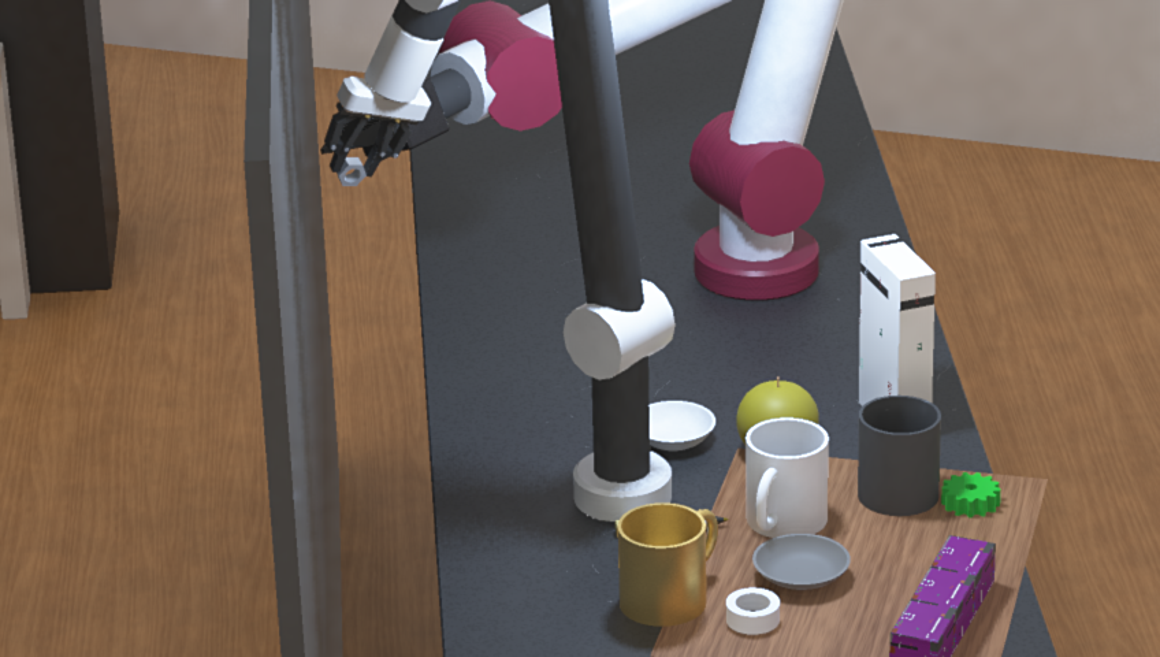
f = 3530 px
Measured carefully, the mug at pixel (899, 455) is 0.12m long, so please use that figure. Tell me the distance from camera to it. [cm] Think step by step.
Actual size ≈ 12.0 cm (your figure)
Edge pixels: (899, 396), (899, 515)
Size in the image = 515 - 396 = 119 px
Distance from the camera = focal length * actual size / size in the image = 3530 * 12.0 / 119 = 356.0 cm
